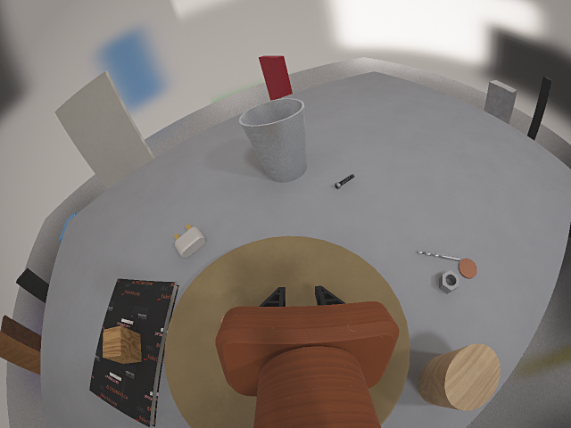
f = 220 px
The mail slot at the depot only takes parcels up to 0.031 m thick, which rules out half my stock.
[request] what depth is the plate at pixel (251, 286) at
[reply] Roughly 0.221 m.
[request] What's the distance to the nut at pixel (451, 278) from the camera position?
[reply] Its depth is about 0.173 m.
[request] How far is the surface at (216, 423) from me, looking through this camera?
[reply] Approximately 0.123 m.
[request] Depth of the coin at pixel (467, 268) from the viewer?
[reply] That's 0.174 m.
